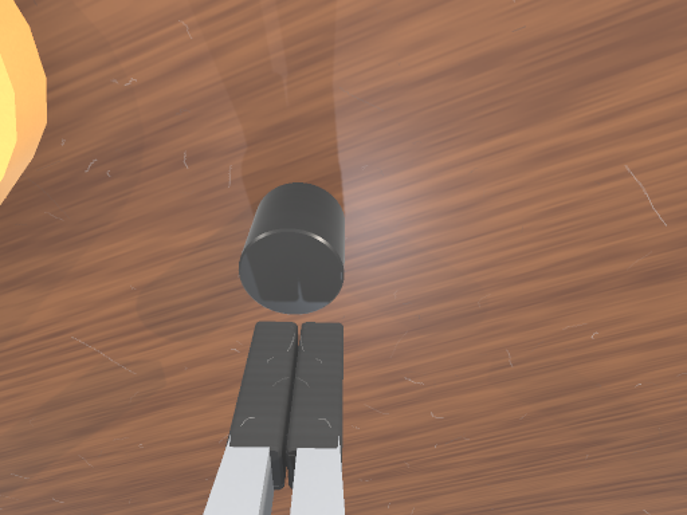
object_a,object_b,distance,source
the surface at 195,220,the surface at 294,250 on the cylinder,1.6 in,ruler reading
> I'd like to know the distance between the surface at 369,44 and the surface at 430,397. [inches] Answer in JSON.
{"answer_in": 4.8}
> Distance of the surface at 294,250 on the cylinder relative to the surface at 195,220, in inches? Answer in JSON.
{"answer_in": 1.6}
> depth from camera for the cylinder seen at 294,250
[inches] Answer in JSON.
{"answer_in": 4.2}
